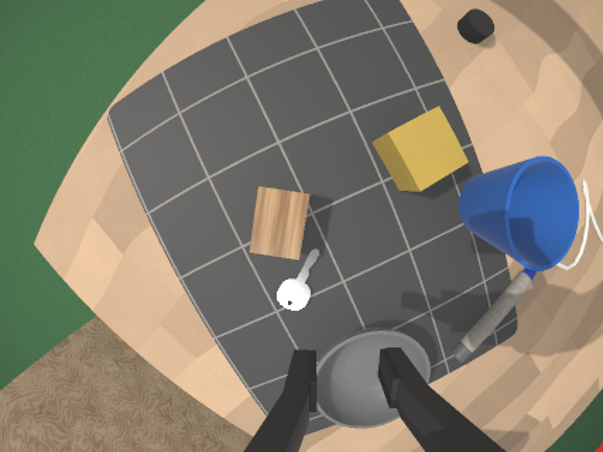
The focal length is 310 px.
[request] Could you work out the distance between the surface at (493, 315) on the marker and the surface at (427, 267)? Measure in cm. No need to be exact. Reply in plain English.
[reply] Just about 8 centimetres.
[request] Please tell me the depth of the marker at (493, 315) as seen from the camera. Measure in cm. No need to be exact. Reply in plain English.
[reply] Somewhere near 22 centimetres.
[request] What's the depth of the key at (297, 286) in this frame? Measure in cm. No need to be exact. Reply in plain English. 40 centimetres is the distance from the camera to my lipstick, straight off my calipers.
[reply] Roughly 23 centimetres.
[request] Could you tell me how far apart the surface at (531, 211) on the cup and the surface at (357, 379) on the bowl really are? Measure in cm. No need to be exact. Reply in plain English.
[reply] ~20 centimetres
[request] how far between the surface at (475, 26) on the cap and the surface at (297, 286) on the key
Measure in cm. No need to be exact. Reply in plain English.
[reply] approx 26 centimetres
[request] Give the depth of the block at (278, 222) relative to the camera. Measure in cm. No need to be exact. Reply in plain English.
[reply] 20 centimetres from the camera.
